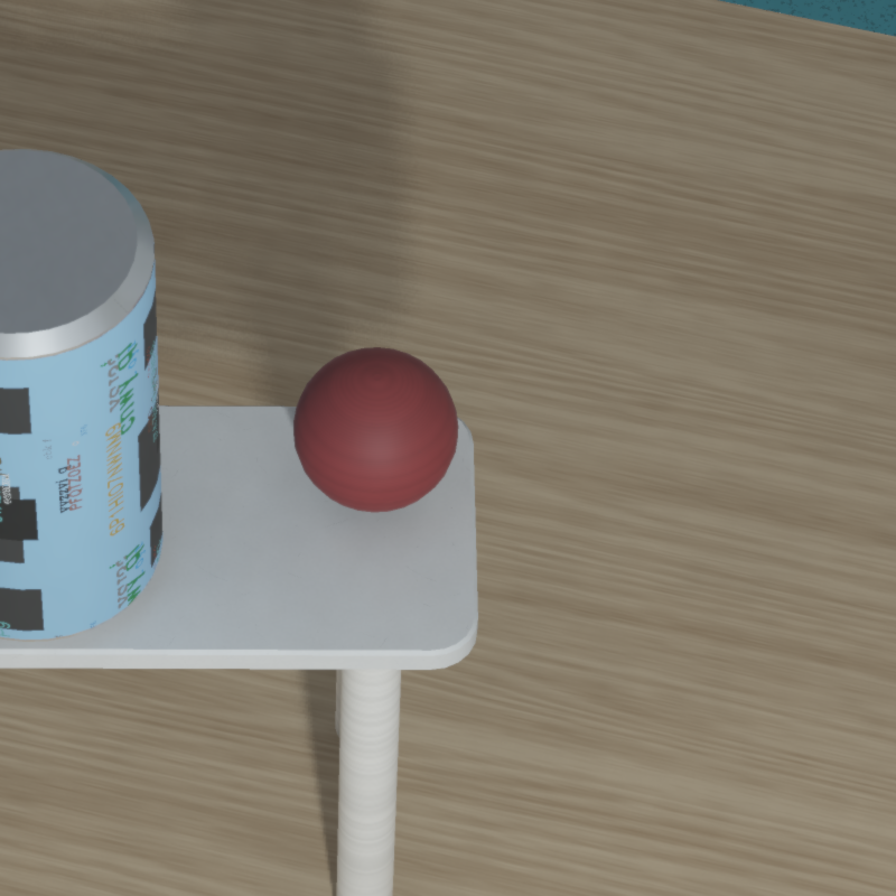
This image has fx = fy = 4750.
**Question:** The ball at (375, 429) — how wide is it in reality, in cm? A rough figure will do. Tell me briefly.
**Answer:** Somewhere near 4 cm.

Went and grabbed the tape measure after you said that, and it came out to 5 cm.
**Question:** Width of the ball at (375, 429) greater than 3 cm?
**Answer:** Yes

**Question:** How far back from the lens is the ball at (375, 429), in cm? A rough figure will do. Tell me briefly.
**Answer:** 144 cm from the camera.

